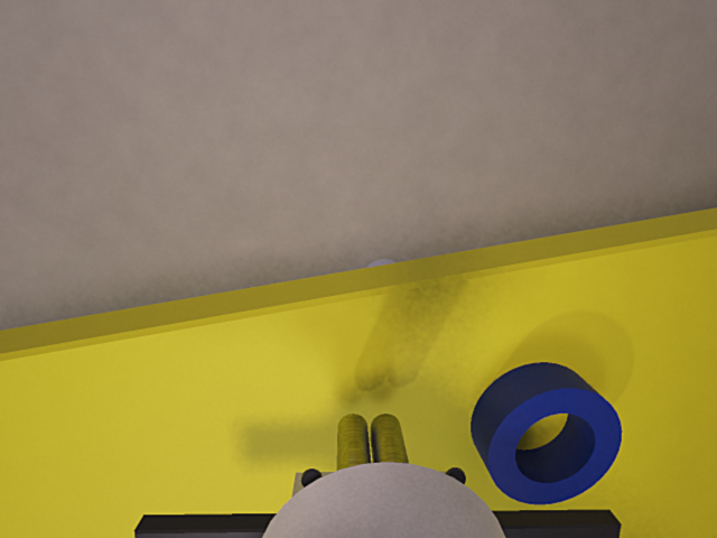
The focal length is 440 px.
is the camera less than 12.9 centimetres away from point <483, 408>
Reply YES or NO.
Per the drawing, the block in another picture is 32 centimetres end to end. NO.
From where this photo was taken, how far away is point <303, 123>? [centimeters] ~81.9 centimetres.
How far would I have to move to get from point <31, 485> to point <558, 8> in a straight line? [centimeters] ~98.1 centimetres.
